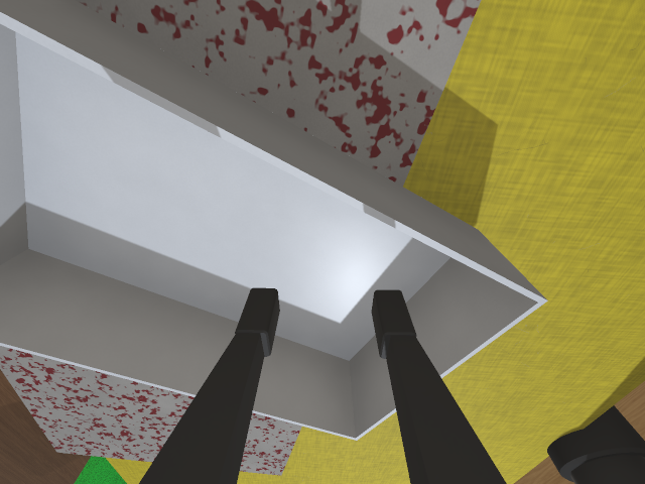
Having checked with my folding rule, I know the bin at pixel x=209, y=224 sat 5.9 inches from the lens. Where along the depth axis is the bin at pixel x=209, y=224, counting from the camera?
5.9 inches
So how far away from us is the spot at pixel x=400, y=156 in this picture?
5.2 inches
